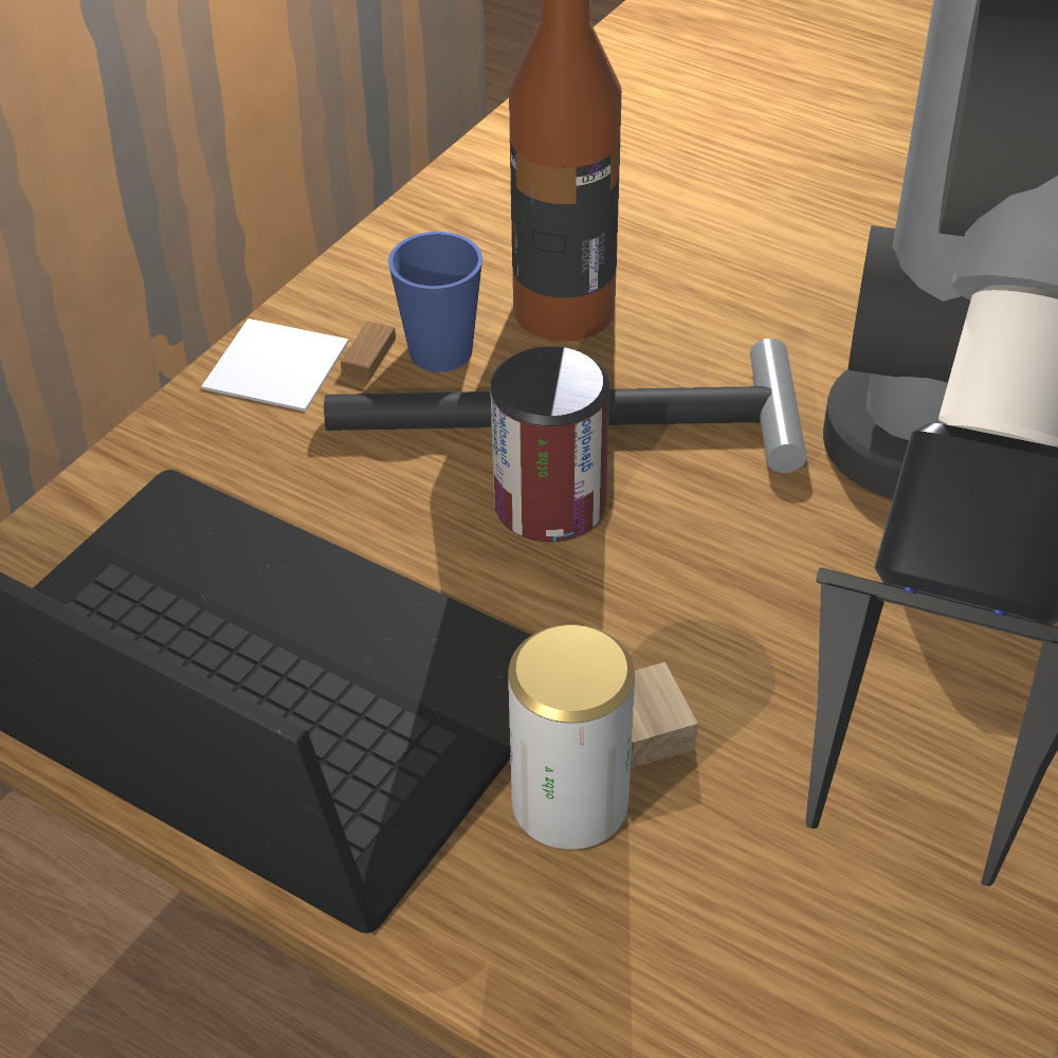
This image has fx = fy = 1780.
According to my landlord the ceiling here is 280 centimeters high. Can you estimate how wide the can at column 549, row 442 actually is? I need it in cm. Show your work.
Depth ≈ 111.5 cm
Opposite edges: (492, 443), (607, 443)
Size in pixels = 607 - 492 = 115 px
Real size = depth * size in pixels / focal length = 111.5 * 115 / 1780 = 7.2 cm
